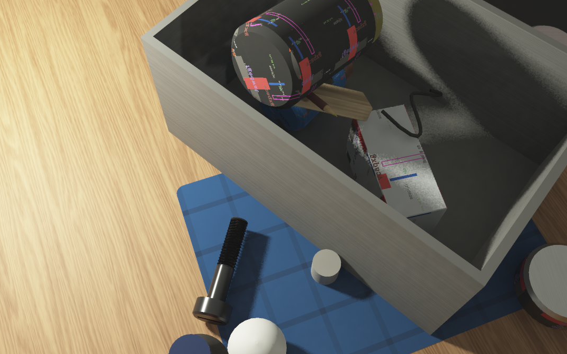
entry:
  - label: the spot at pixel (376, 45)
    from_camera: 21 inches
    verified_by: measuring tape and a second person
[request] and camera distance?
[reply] 21 inches
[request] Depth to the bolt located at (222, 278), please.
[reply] about 16.9 inches
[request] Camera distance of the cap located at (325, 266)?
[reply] about 17.1 inches
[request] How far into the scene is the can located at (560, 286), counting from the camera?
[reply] about 16.8 inches
